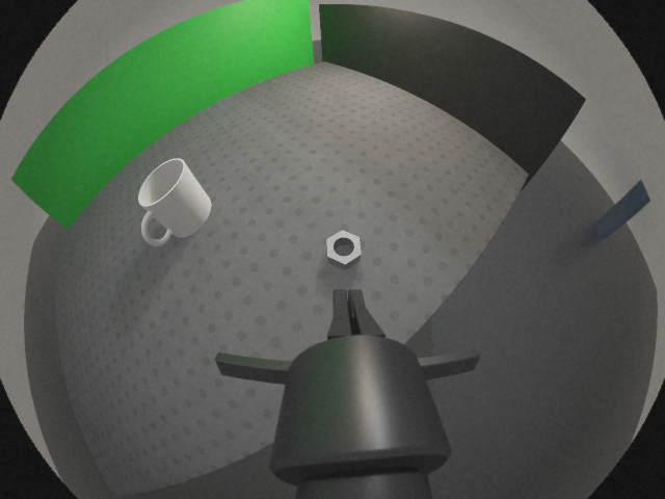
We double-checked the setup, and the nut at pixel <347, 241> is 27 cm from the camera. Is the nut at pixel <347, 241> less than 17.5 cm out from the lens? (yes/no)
no
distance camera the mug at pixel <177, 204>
24.3 cm
